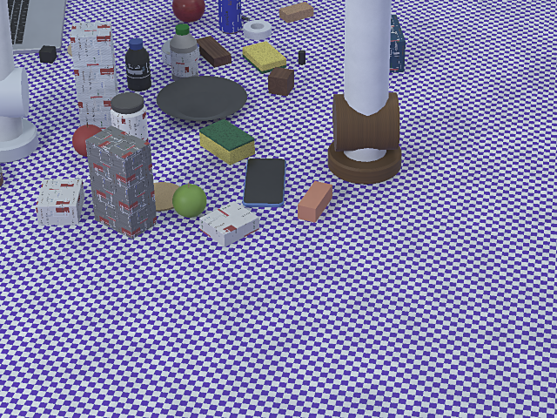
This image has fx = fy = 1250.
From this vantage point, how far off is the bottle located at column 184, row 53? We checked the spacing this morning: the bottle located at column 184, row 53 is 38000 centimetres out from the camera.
About 270 centimetres, going by the photo. Is 38000 centimetres a typo?
